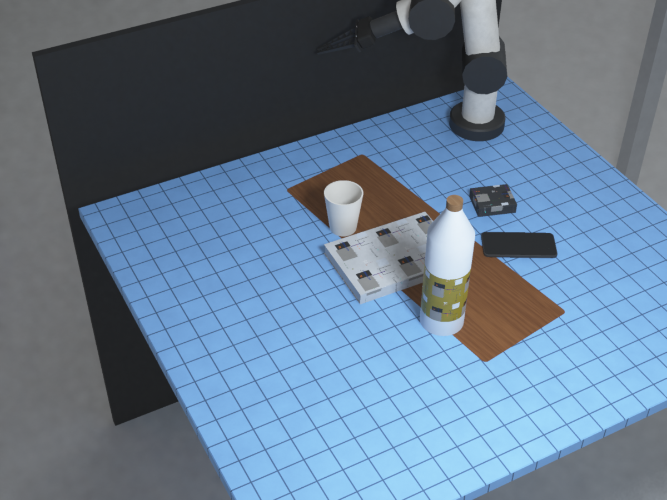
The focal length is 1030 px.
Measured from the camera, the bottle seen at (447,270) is 191 centimeters away.
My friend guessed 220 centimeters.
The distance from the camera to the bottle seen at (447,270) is 191 centimeters.
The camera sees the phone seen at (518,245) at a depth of 222 centimeters.
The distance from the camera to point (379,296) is 211 centimeters.
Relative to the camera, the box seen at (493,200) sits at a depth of 230 centimeters.
